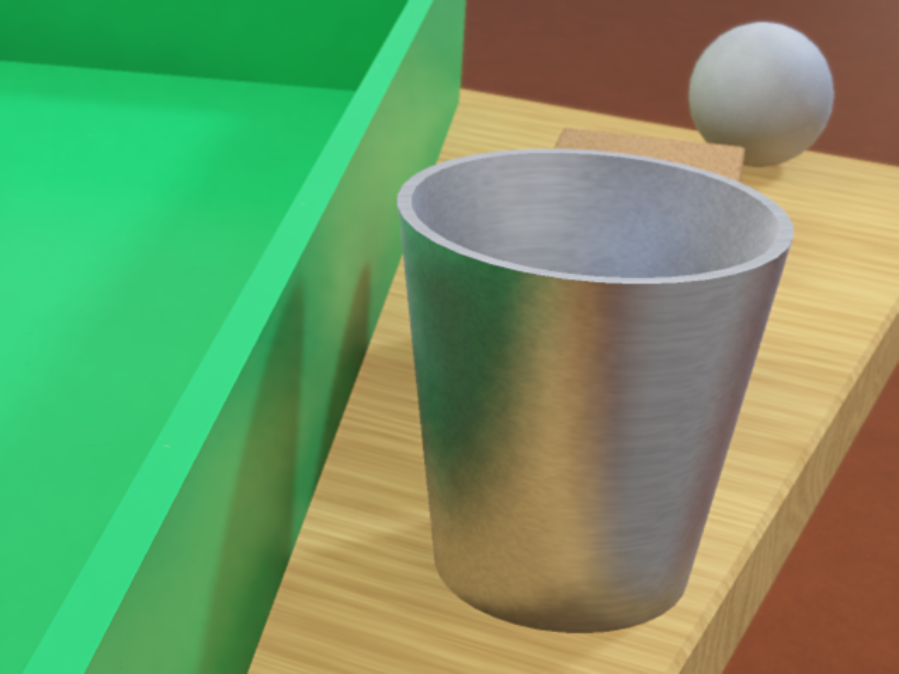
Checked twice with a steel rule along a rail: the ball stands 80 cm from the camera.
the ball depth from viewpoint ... 80 cm.
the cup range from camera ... 42 cm.
